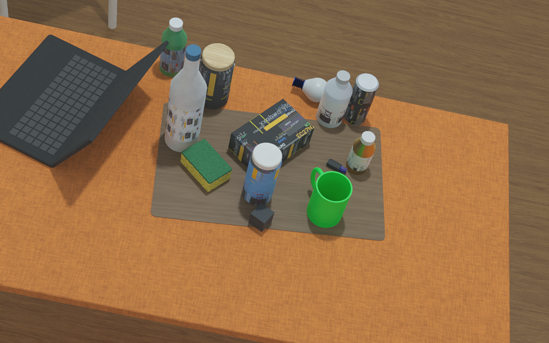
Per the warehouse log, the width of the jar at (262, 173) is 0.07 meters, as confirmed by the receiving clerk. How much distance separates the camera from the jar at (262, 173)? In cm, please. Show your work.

Real size = 7.0 cm (from the question)
Opposite edges: (247, 169), (277, 178)
Size in pixels = √((277 - 247)² + (178 - 169)²) = 31 px
Focal length ≈ 940 px
Distance from the camera = focal length × real size / size in pixels = 940 × 7.0 / 31 = 212.3 cm
